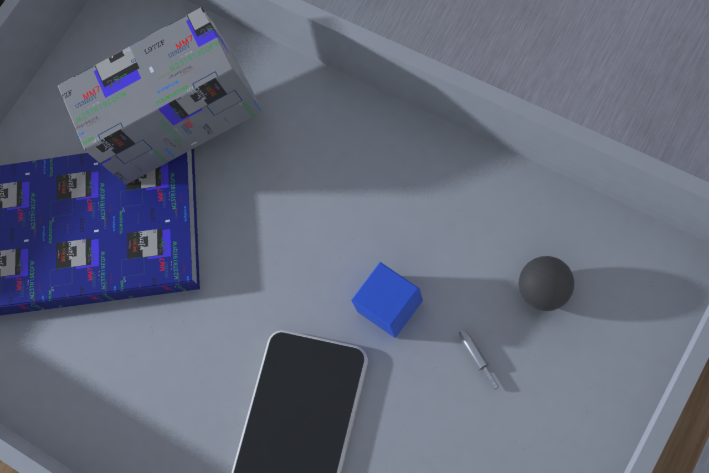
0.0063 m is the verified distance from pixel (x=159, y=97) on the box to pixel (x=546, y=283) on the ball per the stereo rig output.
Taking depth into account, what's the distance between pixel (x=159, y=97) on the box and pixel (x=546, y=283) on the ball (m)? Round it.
That 0.0063 m doesn't fit this picture. I'd estimate 0.31 m.

